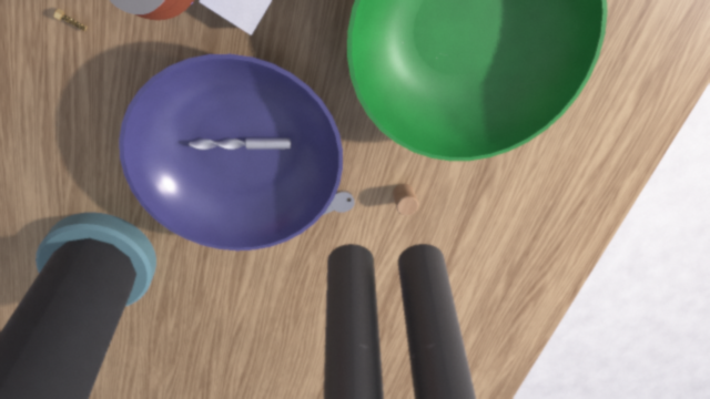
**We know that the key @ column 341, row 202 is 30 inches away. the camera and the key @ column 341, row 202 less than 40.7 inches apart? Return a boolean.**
true

